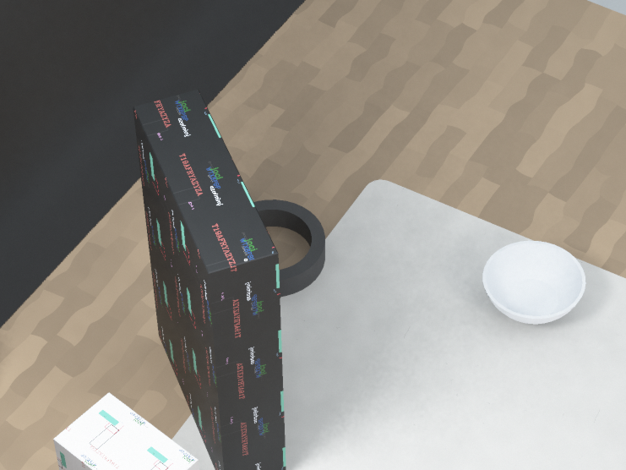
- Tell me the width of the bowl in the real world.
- roughly 0.1 meters
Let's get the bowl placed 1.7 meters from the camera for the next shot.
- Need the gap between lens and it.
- Maybe 1.8 meters.
